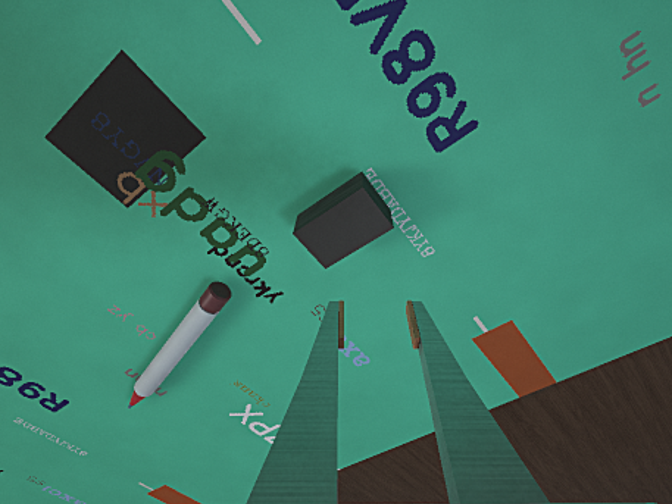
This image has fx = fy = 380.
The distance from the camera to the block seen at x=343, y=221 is 16.4 centimetres.
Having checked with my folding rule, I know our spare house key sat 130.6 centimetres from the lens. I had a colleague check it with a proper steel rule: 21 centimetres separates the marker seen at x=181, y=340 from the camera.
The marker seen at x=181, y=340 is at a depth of 21 centimetres.
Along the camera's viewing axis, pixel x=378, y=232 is 16.3 centimetres out.
